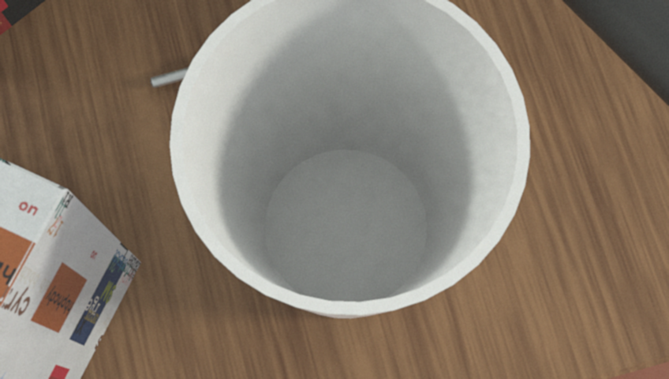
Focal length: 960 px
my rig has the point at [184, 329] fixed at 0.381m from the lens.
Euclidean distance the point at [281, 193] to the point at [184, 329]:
0.067m.
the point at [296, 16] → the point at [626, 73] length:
0.175m.
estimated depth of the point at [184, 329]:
0.381m.
